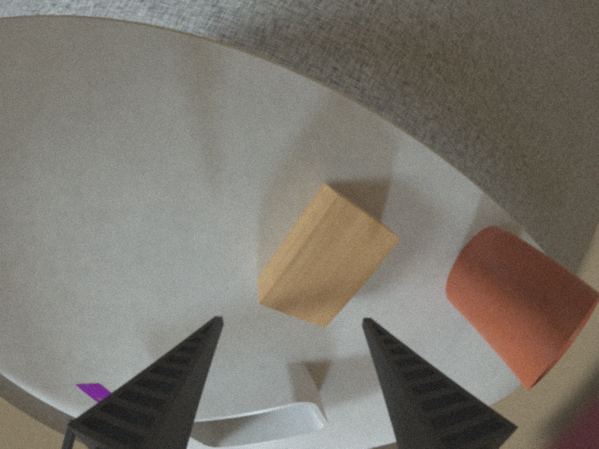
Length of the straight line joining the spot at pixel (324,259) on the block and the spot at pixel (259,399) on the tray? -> Straight line: 131 millimetres.
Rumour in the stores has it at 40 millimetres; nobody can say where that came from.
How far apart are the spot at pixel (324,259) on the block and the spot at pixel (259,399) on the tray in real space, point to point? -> Roughly 131 millimetres.
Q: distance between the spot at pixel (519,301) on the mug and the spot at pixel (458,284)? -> The distance is about 59 millimetres.
